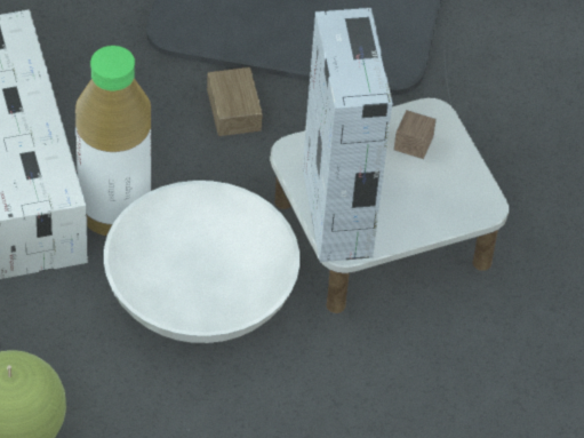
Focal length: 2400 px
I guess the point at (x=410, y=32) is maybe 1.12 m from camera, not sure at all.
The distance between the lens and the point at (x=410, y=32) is 1.89 m.
